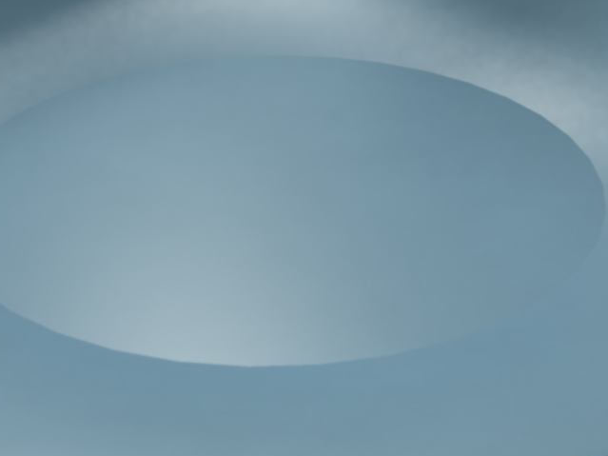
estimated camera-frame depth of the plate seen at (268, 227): 32.1 cm
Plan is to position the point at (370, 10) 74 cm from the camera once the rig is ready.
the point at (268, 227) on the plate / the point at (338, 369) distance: 5.9 cm
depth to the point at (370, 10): 42 cm
